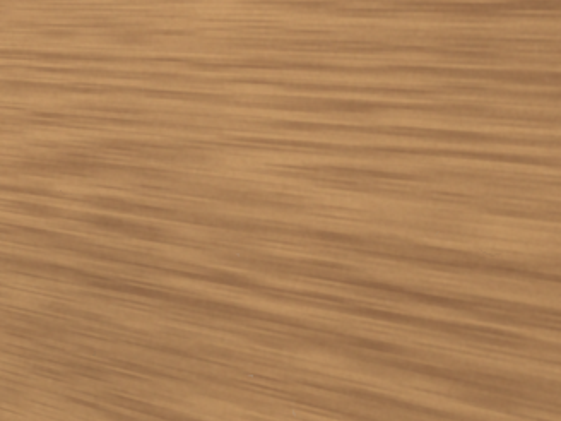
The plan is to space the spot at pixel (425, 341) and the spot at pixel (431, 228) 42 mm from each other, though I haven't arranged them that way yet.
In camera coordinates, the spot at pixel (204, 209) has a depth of 232 mm.
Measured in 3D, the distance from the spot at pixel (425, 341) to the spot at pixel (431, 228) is 34 mm.
